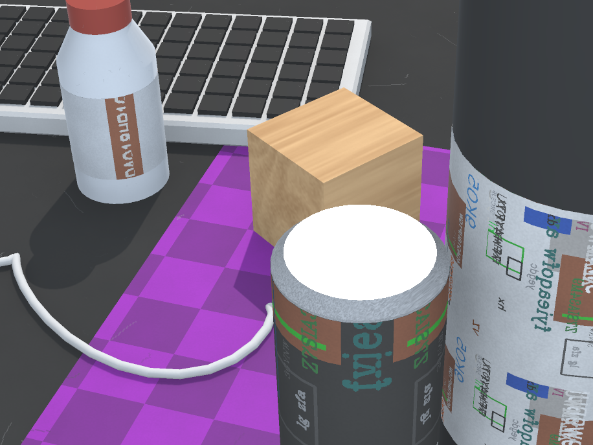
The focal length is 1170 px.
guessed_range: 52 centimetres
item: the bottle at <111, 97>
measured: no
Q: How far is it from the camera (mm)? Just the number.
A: 558
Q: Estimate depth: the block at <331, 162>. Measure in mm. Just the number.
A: 514
